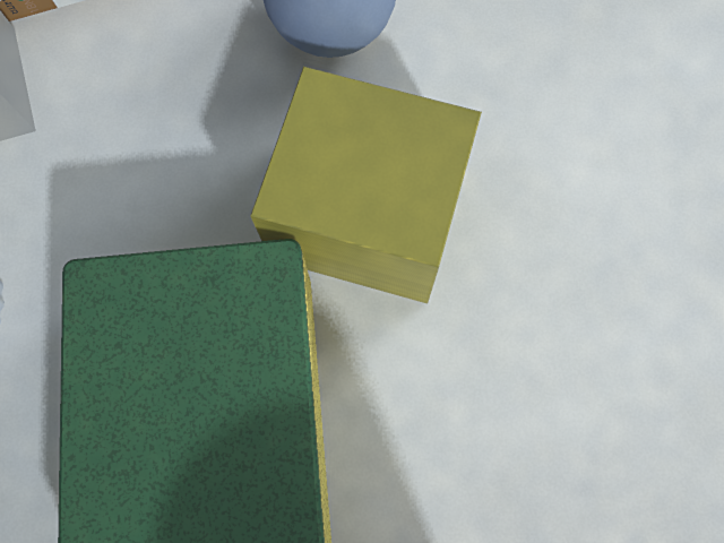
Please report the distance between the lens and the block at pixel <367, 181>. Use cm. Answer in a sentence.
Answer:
I'd say 19.5 centimeters.
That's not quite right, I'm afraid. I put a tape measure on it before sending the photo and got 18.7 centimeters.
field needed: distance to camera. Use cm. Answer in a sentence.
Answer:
It's 18.7 centimeters away.
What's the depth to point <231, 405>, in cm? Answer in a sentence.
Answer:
The depth is 17.5 centimeters.
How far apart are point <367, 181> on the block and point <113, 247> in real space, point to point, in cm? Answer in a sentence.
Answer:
It comes to 8.6 centimeters.
